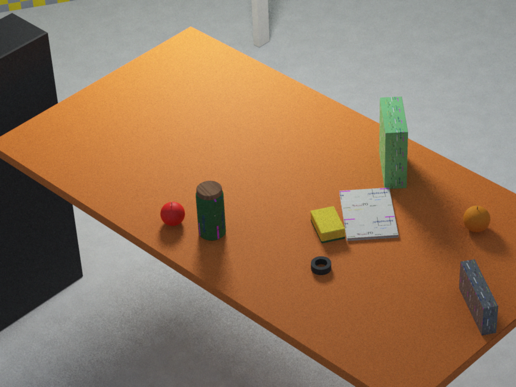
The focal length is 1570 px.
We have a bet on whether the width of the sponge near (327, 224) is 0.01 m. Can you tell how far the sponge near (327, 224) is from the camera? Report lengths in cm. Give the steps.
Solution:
Real size ≈ 7.4 cm
Endpoints: (315, 230), (339, 218)
Size in the image = √((339 - 315)² + (230 - 218)²) = 27 px
Depth = focal length × real size / size in the image = 1570 × 7.4 / 27 = 430.3 cm
